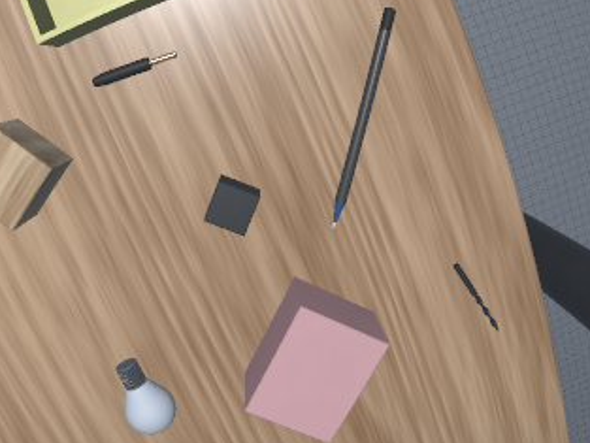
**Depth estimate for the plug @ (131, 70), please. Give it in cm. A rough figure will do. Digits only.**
36

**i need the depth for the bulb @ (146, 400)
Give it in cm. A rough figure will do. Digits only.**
39

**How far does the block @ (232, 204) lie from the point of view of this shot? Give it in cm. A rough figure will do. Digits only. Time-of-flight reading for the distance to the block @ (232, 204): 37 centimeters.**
37

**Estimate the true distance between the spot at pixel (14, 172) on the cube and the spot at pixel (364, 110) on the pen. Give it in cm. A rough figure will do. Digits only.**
22

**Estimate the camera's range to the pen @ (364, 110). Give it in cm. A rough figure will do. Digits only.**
38

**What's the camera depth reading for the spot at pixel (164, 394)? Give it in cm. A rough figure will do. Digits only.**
40

